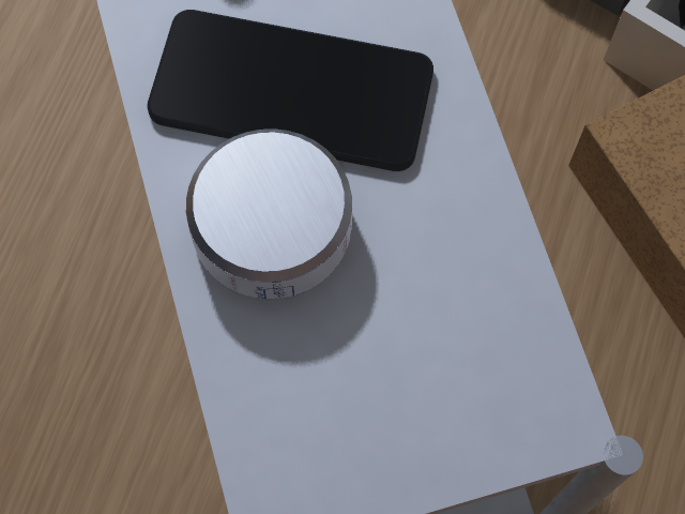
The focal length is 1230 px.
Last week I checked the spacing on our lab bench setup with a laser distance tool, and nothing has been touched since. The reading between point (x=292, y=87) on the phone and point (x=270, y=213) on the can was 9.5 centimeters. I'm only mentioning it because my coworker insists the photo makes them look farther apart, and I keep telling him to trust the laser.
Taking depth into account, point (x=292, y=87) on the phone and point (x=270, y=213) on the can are 9.5 centimeters apart.
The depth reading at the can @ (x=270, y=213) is 64.3 centimeters.
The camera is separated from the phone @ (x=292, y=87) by 70.2 centimeters.
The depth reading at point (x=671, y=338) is 95.5 centimeters.
